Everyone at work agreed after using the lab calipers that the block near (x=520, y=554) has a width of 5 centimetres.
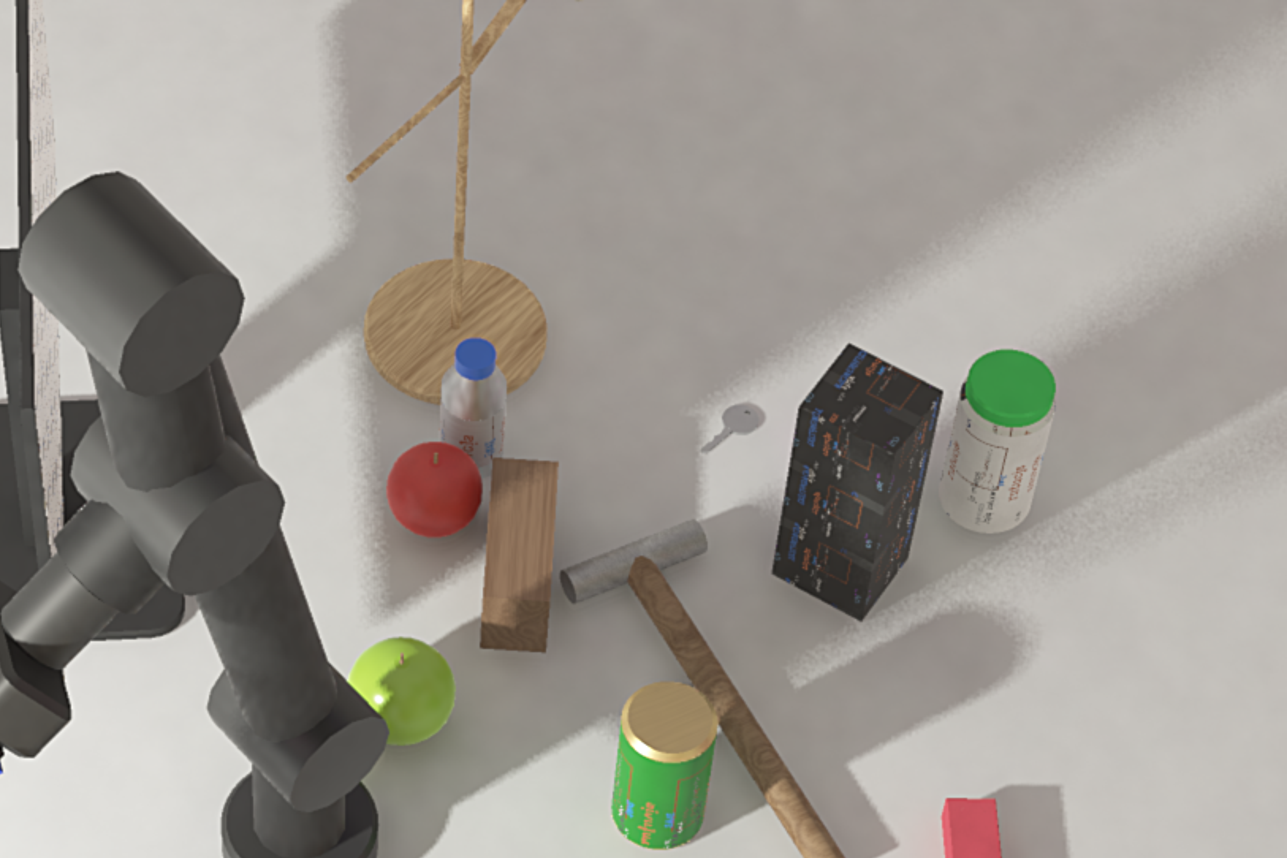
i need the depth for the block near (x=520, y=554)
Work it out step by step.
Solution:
Actual span ≈ 5.0 cm (given)
Edges: (487, 552), (551, 557)
Apparent span = √((551 - 487)² + (557 - 552)²) = 64 px
Focal length ≈ 3640 px
Depth = focal length · actual span / apparent span = 3640 · 5.0 / 64 = 284.4 cm
